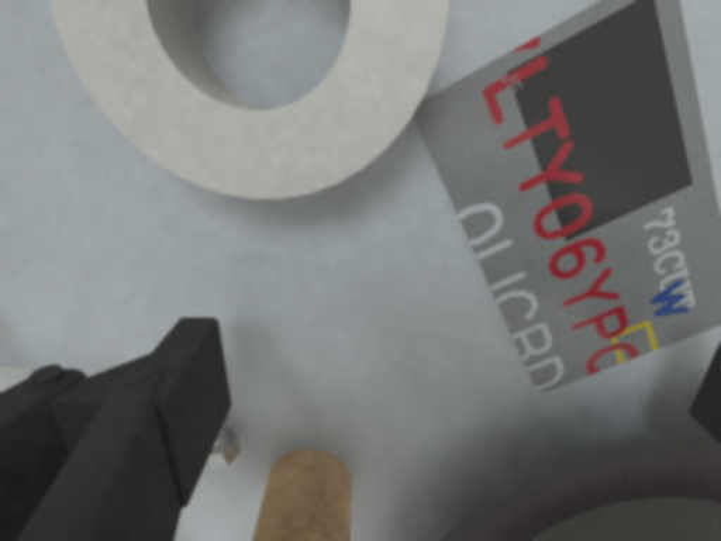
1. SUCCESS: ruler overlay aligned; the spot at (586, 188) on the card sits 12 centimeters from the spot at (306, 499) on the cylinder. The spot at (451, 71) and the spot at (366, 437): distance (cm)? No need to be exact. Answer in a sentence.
The straight-line distance between the spot at (451, 71) and the spot at (366, 437) is 12 centimeters.
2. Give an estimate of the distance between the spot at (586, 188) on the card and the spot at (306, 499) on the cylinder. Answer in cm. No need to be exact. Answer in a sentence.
The segment joining the spot at (586, 188) on the card and the spot at (306, 499) on the cylinder has a length of 12 centimeters.
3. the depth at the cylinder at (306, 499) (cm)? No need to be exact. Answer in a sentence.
The camera is separated from the cylinder at (306, 499) by 12 centimeters.
